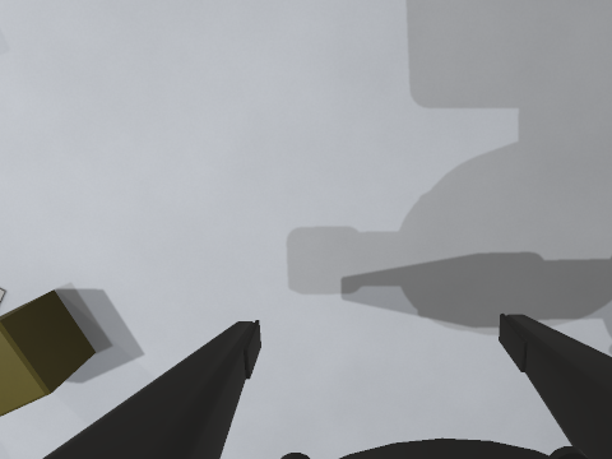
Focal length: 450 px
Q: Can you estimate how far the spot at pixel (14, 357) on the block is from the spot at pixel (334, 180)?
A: 12.7cm
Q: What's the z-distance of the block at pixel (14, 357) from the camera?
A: 16.3cm
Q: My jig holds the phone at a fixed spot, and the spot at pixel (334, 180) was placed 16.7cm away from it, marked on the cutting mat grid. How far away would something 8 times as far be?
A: 133.6cm
